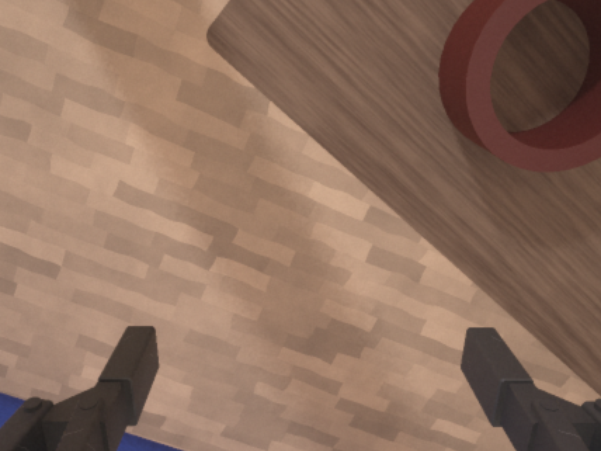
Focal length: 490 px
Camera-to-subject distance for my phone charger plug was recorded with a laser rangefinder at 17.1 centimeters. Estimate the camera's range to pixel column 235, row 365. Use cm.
36.9
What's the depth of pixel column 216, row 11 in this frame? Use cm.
27.6
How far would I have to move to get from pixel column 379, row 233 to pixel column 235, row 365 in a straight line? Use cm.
15
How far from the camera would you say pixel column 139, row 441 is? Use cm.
55.5
